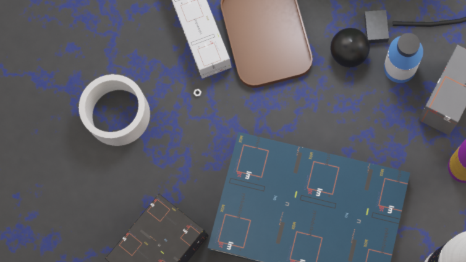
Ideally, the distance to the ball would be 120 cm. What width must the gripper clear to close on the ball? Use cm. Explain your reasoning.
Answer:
Depth ≈ 126.8 cm
Endpoints: (336, 61), (363, 33)
Apparent size = √((363 - 336)² + (61 - 33)²) = 39 px
Focal length ≈ 890 px
Physical size = depth · apparent size / focal length = 126.8 · 39 / 890 = 5.6 cm
